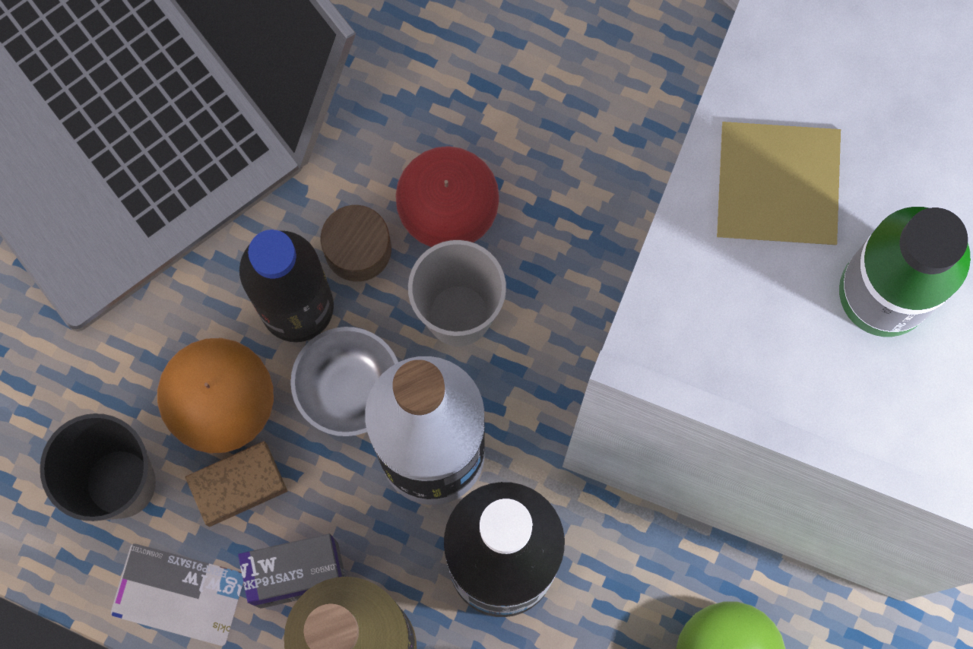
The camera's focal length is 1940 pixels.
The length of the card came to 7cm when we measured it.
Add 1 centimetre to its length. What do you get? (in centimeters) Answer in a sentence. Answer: That comes to 8 centimetres.
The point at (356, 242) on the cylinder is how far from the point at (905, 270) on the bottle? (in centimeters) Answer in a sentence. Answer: I get 45.5 centimetres.
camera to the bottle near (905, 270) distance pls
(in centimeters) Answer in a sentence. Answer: It's 77.4 centimetres away.
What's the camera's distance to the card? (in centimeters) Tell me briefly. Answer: Depth: 114.3 centimetres.
